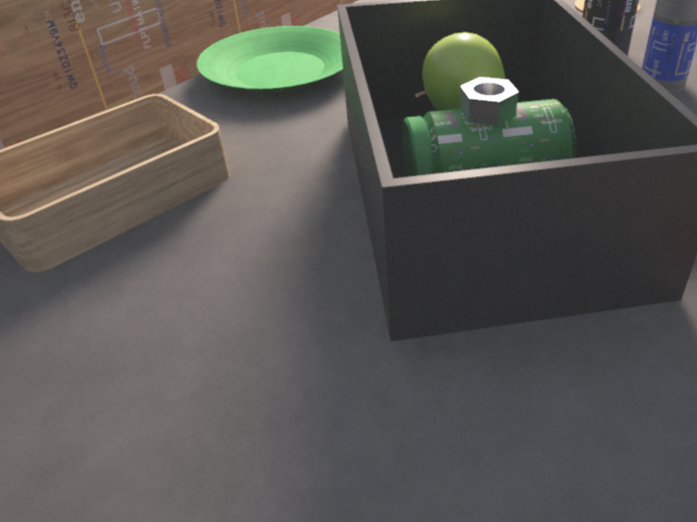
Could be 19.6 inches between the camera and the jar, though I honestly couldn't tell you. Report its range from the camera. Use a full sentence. The camera is separated from the jar by 18.8 inches.
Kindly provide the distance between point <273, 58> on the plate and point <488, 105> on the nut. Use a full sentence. From point <273, 58> on the plate to point <488, 105> on the nut it is 15.4 inches.
